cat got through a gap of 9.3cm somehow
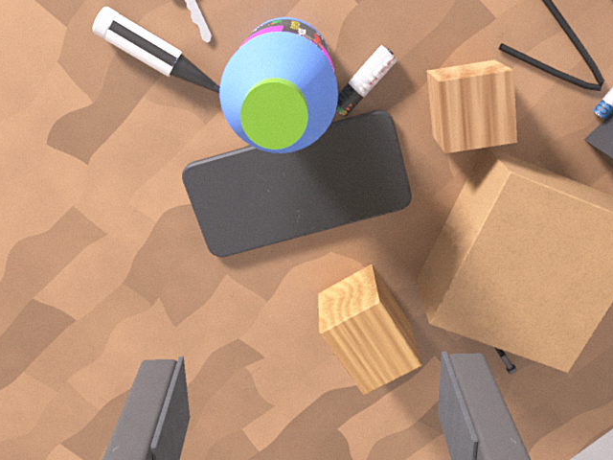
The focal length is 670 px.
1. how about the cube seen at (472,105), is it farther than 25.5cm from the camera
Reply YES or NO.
YES
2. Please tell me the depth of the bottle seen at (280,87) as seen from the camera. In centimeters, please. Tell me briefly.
29.1cm.
